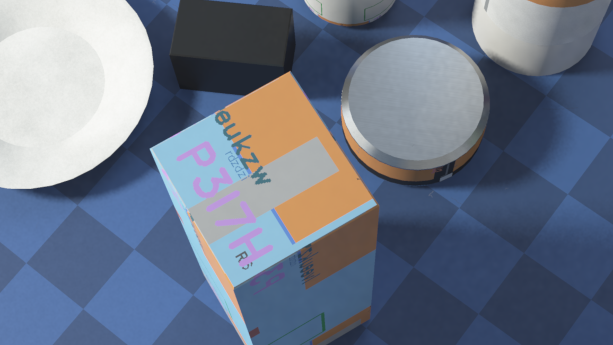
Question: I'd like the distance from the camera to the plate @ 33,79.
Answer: 69.7 cm

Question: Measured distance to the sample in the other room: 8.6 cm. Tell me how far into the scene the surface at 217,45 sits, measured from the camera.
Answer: 65.3 cm

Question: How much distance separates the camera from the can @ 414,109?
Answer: 64.8 cm

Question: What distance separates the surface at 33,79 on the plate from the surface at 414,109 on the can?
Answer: 23.6 cm

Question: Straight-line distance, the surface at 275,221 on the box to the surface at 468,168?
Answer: 24 cm

